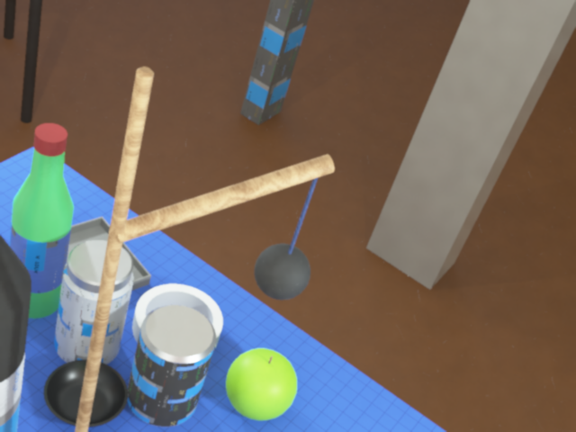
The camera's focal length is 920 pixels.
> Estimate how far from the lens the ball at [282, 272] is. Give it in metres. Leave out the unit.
0.705
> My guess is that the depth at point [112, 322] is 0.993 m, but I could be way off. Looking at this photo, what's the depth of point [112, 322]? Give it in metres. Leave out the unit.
0.923
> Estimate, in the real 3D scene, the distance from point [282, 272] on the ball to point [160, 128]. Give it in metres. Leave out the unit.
1.755
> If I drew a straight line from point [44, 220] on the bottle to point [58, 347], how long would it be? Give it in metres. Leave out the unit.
0.141
